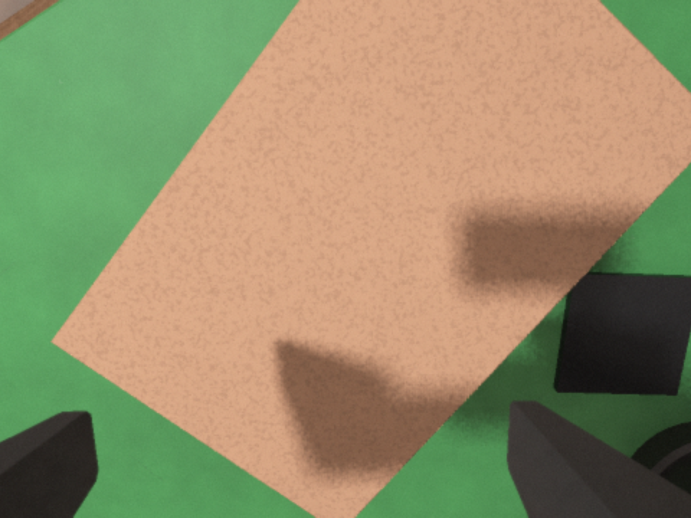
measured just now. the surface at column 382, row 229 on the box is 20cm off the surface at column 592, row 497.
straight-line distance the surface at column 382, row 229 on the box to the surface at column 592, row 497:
20cm
